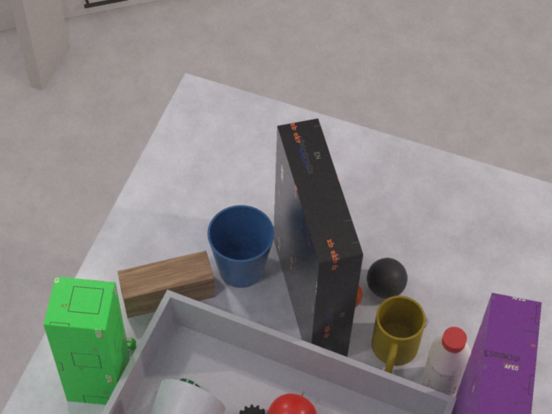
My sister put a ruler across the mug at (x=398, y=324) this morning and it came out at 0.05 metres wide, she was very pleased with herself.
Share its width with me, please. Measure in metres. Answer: 0.05 metres
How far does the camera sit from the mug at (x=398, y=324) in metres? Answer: 1.27 metres
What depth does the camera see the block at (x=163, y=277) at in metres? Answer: 1.25 metres
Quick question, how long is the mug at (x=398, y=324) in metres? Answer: 0.08 metres
